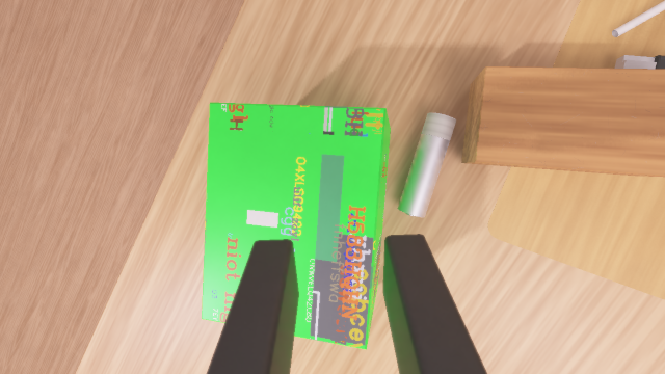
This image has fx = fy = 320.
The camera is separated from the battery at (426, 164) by 0.2 m.
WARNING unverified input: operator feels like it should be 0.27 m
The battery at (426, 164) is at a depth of 0.2 m.
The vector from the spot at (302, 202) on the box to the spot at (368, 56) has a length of 0.13 m.
